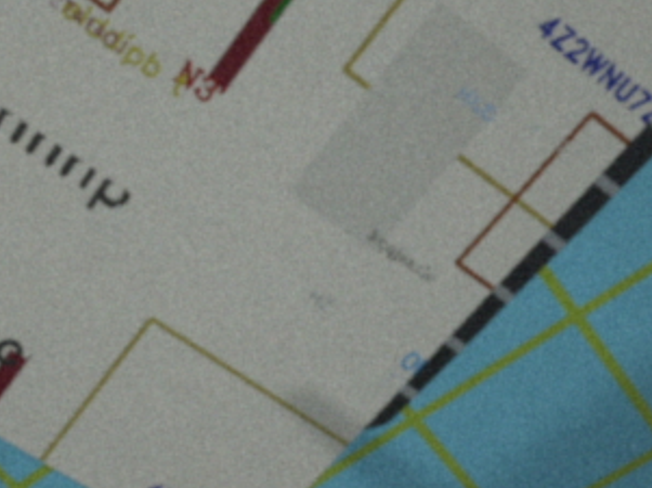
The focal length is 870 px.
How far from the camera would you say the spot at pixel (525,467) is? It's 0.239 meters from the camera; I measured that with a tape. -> 0.239 meters.
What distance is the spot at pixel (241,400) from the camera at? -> 0.222 meters.
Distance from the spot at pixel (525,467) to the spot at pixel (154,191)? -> 0.123 meters.
